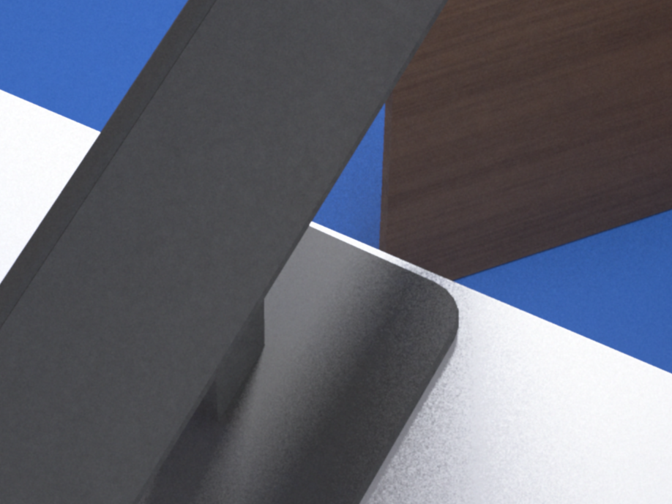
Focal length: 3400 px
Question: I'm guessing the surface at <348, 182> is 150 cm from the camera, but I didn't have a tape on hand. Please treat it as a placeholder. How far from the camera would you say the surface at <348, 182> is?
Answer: The surface at <348, 182> sits about 289 cm away.

